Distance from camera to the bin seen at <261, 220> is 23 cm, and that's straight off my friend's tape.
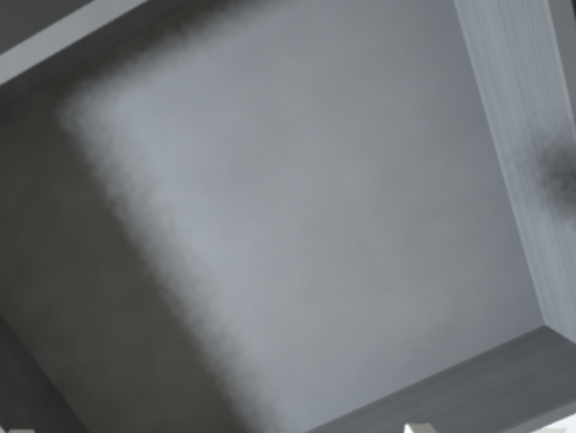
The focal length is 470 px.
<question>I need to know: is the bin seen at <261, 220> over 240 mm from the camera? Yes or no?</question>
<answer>No.</answer>
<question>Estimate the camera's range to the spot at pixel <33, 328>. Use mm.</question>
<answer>~218 mm.</answer>
